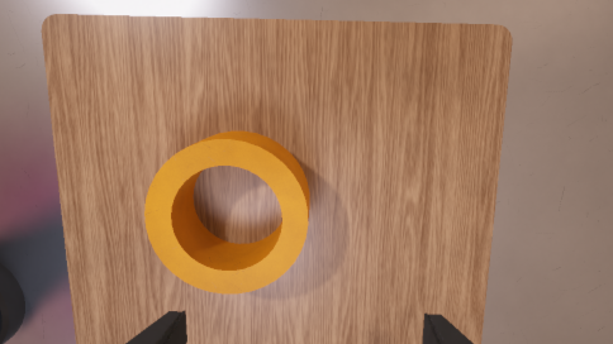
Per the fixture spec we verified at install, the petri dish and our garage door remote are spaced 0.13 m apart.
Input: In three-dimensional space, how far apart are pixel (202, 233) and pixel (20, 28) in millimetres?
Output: 202
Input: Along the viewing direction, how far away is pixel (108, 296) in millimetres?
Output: 342
